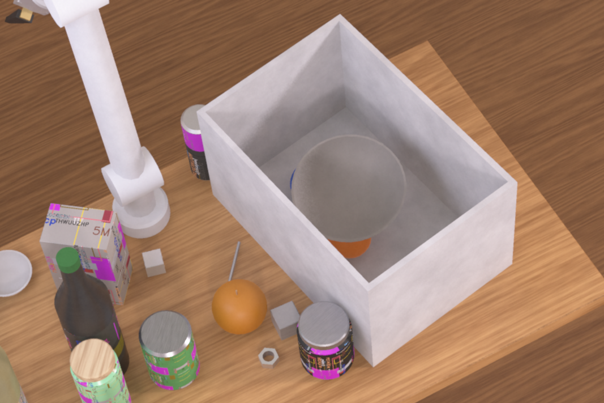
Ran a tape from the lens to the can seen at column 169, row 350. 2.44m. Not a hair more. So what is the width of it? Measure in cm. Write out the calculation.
Depth = 244.0 cm (from the question)
Edge pixels: (143, 356), (194, 343)
Apparent size = √((194 - 143)² + (356 - 343)²) = 53 px
Focal length ≈ 1840 px
Physical size = depth × apparent size / focal length = 244.0 × 53 / 1840 = 7.0 cm
